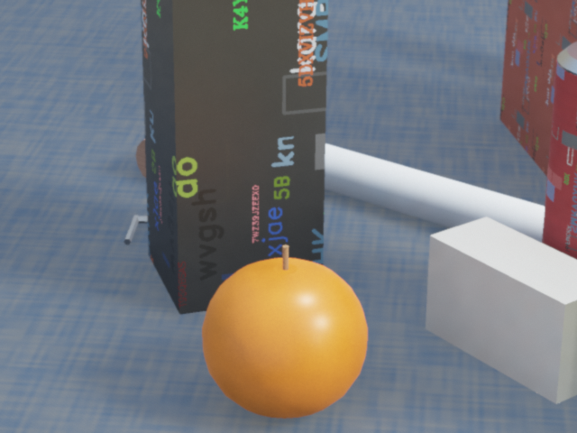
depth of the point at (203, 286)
28.9 inches
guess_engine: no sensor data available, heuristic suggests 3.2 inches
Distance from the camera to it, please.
28.9 inches
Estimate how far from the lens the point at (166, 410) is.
26 inches
